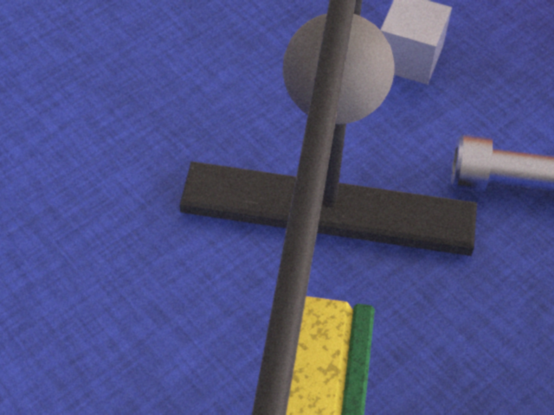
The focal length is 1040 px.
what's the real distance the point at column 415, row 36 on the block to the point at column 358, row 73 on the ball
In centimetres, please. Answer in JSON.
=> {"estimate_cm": 26.4}
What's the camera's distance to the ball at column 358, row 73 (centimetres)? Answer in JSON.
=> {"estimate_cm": 35.5}
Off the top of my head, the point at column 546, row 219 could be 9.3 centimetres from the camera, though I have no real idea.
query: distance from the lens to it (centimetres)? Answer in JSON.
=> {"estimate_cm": 58}
